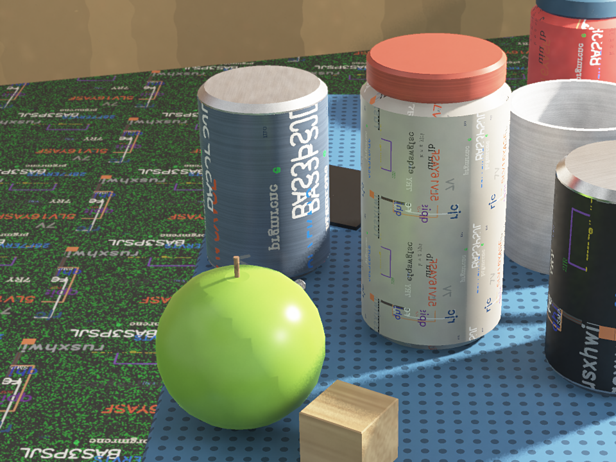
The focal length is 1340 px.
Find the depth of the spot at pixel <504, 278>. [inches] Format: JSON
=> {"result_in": 30.7}
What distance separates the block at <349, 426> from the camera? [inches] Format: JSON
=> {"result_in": 23.1}
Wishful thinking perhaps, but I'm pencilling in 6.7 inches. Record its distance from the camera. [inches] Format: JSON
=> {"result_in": 23.1}
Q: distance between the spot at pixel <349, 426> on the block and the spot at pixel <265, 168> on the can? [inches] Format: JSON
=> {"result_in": 8}
